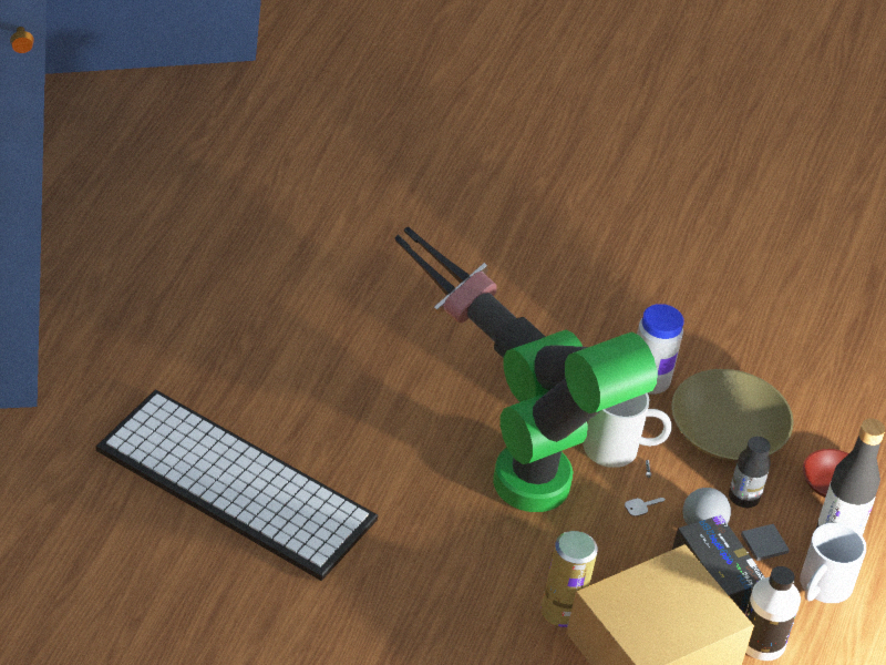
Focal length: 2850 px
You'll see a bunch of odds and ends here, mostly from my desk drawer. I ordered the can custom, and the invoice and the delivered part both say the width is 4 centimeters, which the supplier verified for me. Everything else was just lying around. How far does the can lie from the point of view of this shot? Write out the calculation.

Physical size = 4.0 cm (given)
Edge pixels: (548, 574), (588, 583)
Size in pixels = sqrt((588 - 548)^2 + (583 - 574)^2) = 41 px
Distance from the camera = focal length * physical size / size in pixels = 2850 * 4.0 / 41 = 278.0 cm
